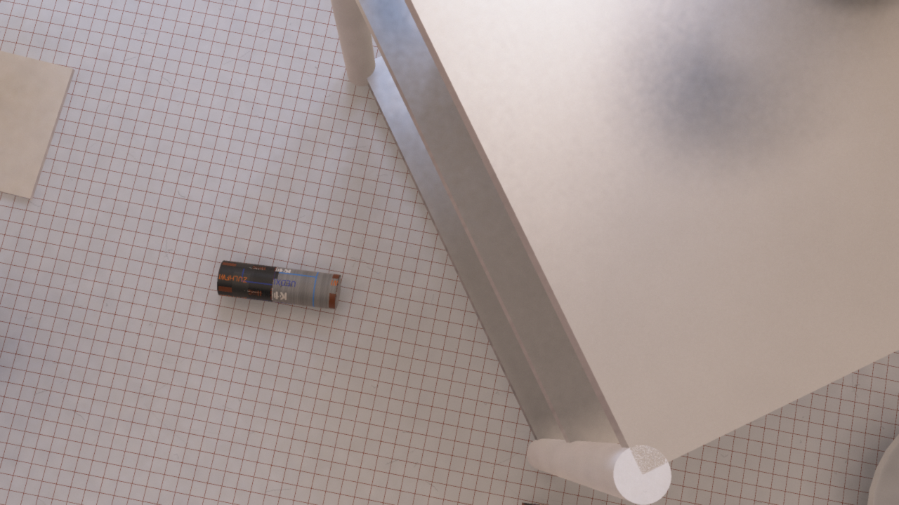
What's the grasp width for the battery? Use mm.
20 mm

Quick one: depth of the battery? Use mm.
584 mm

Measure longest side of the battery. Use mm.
71 mm

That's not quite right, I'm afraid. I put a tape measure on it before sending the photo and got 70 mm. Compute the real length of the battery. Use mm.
70 mm

